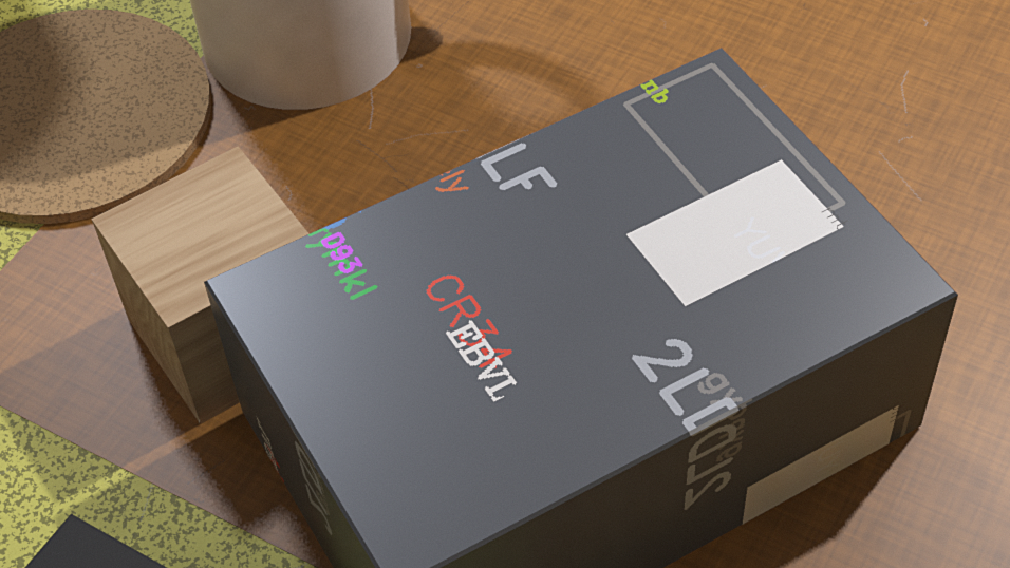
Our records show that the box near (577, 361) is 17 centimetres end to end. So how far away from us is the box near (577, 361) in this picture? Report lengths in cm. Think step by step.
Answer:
Physical size = 17.0 cm (as stated)
Endpoints: (295, 500), (858, 190)
Size in the image = √((858 − 295)² + (500 − 190)²) = 643 px
Focal length ≈ 1680 px
Depth = focal length × physical size ÷ size in the image = 1680 × 17.0 ÷ 643 = 44.4 cm
